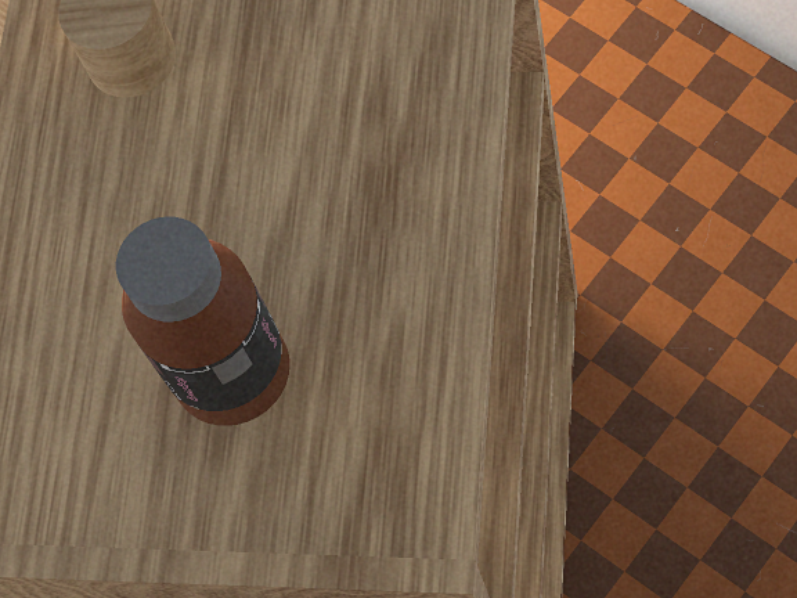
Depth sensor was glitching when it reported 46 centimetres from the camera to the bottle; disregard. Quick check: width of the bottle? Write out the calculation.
Depth ≈ 59.2 cm
Endpoints: (147, 356), (253, 283)
Span in pixels = √((253 − 147)² + (356 − 283)²) = 129 px
Focal length ≈ 1860 px
True span = depth × span in pixels ÷ focal length = 59.2 × 129 ÷ 1860 = 4.1 cm
